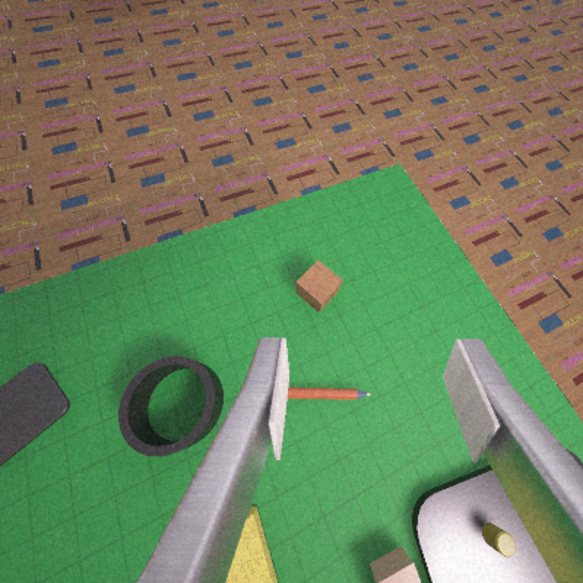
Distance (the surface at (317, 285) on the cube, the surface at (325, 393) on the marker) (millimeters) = 129
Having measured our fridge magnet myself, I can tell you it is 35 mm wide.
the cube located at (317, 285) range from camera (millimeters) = 391
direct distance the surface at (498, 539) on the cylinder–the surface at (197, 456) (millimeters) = 320
